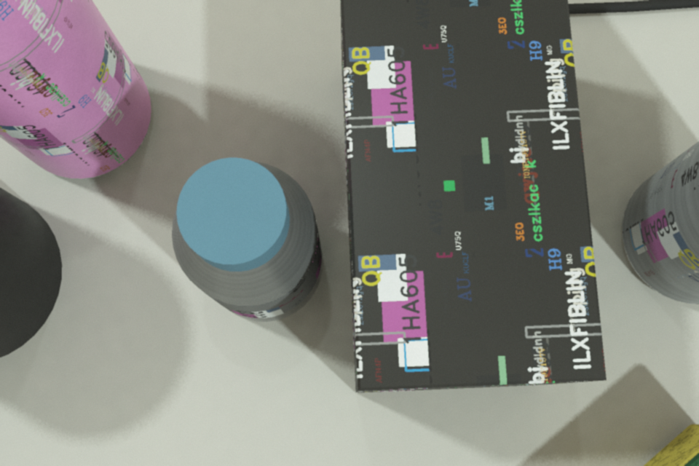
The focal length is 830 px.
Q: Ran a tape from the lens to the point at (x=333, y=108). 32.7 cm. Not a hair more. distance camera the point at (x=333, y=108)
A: 32.7 cm.
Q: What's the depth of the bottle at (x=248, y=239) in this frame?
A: 22.4 cm.
